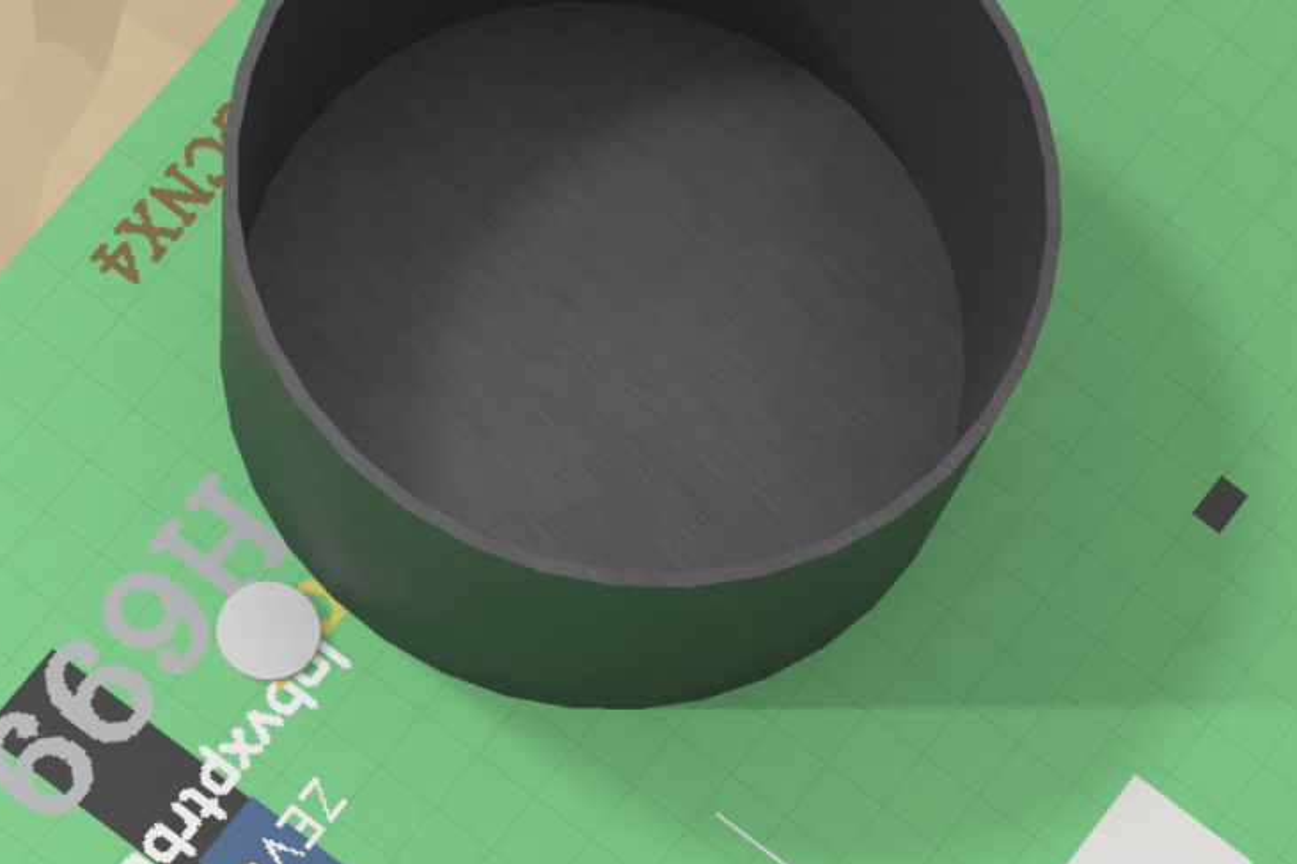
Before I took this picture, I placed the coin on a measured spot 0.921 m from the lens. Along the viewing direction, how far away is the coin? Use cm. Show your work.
Depth = 92.1 cm (as stated)
So the depth is 92.1 cm.
